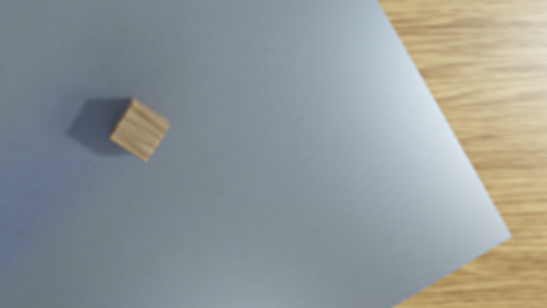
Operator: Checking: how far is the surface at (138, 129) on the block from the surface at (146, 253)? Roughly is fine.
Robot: 10 centimetres
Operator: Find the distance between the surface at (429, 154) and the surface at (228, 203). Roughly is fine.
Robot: 15 centimetres
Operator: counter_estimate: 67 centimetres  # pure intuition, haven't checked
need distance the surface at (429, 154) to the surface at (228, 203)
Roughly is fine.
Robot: 15 centimetres
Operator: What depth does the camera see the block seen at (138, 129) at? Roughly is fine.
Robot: 40 centimetres
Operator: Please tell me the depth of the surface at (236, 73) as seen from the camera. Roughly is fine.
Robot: 44 centimetres
